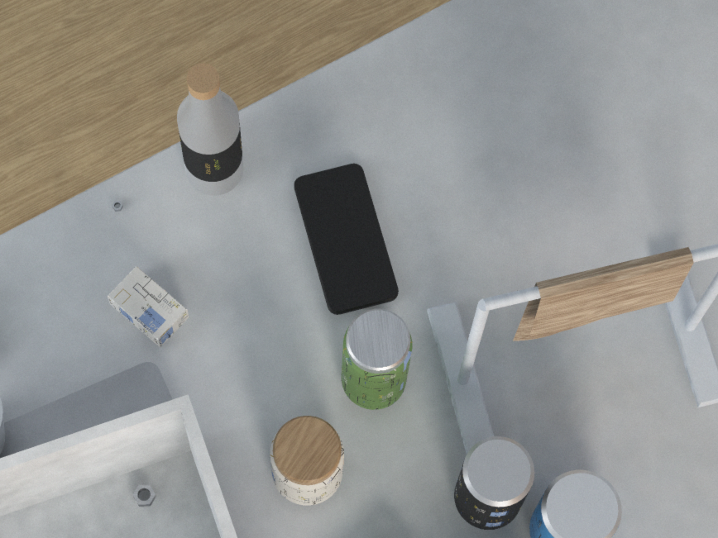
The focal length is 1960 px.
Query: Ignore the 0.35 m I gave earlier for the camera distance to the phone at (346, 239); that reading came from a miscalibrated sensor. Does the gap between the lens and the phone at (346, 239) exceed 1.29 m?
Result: Yes.
